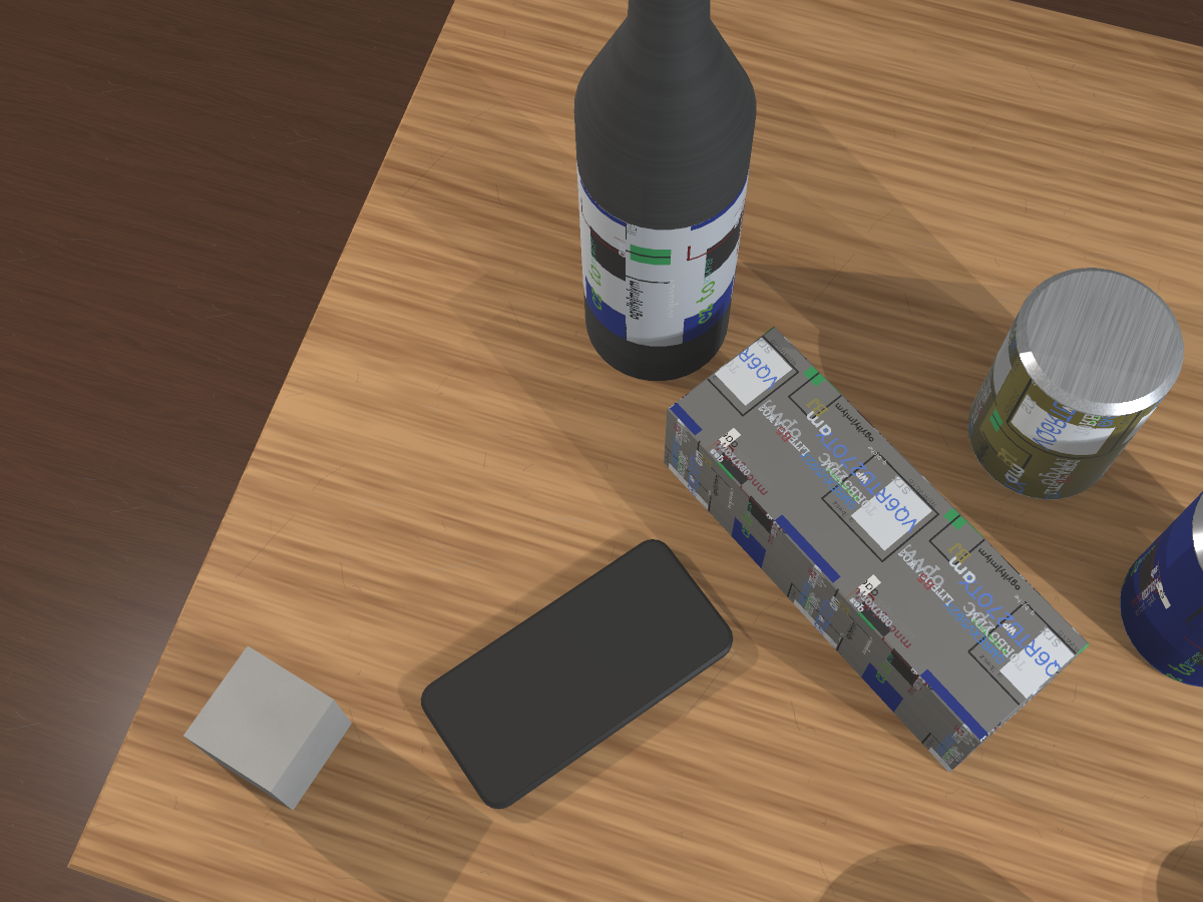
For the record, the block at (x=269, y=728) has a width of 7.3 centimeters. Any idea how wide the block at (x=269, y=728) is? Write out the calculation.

True span = 7.3 cm (from the question)
No estimate is needed, so the answer is 7.3 cm.
